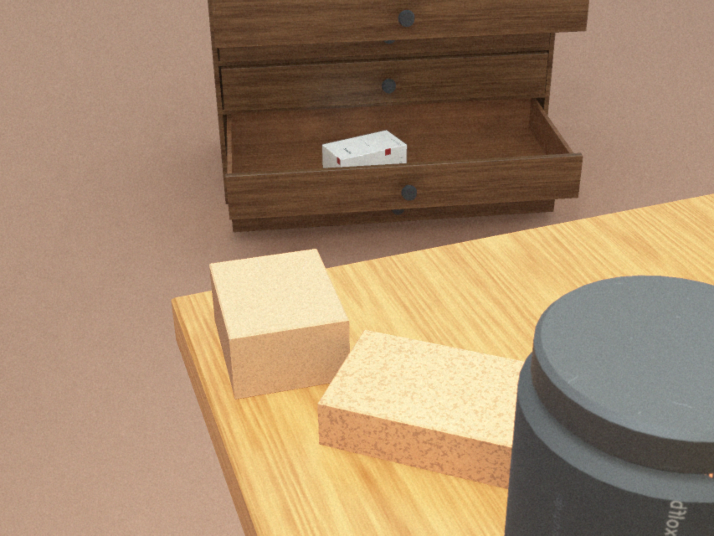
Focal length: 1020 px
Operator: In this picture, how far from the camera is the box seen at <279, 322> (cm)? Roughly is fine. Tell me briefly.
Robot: Around 45 centimeters.
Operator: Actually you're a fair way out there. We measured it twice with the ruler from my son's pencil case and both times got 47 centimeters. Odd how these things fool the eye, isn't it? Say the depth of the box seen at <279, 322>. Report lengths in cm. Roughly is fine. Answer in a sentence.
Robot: It's 47 centimeters, as stated.
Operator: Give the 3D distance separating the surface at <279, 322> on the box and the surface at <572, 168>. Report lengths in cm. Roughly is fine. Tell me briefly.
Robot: 149 centimeters
